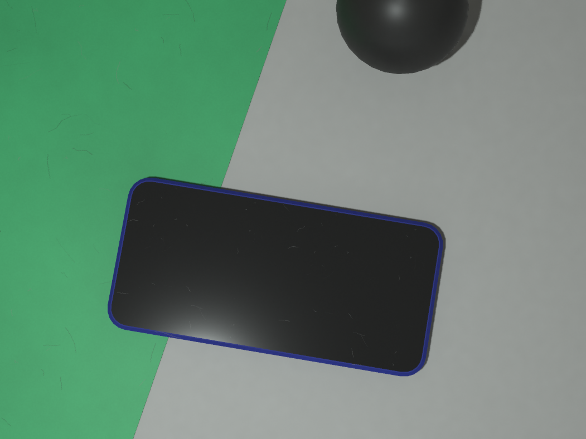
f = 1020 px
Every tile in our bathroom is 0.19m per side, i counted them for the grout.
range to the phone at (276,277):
0.449m
